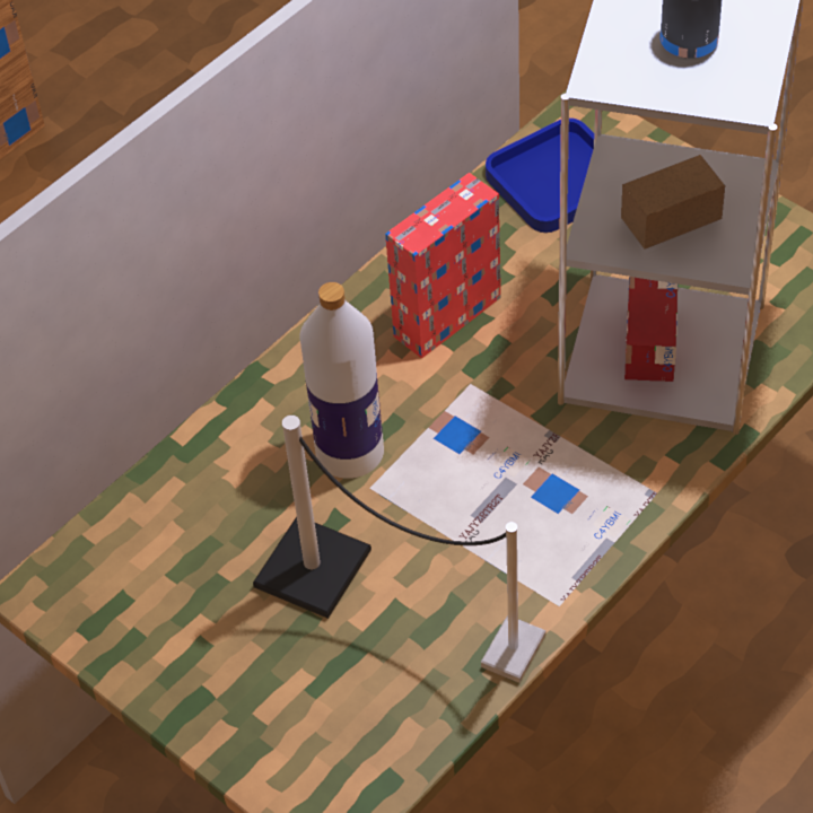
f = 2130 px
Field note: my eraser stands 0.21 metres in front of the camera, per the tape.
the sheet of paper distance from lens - 2.7 metres
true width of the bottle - 0.09 metres
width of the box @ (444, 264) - 0.18 metres
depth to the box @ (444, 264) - 2.73 metres
